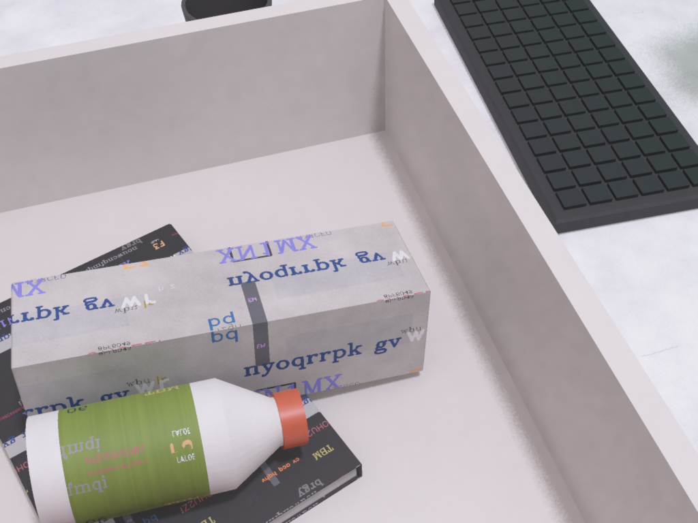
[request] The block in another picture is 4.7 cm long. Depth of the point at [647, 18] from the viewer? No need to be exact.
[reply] In camera coordinates, the point at [647, 18] has a depth of 80 cm.
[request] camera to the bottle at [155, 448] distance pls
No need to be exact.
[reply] The distance between the lens and the bottle at [155, 448] is 43 cm.
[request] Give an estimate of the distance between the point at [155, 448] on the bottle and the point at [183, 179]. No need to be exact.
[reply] Taking depth into account, the point at [155, 448] on the bottle and the point at [183, 179] are 28 cm apart.
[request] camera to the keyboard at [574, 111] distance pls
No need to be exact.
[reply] Relative to the camera, the keyboard at [574, 111] sits at a depth of 69 cm.
